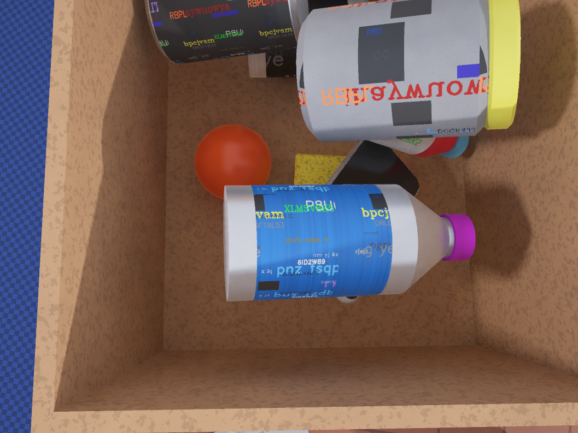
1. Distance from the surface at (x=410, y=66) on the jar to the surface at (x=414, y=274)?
12 cm
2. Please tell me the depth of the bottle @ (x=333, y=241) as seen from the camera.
27 cm
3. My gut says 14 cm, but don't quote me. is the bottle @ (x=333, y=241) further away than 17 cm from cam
yes
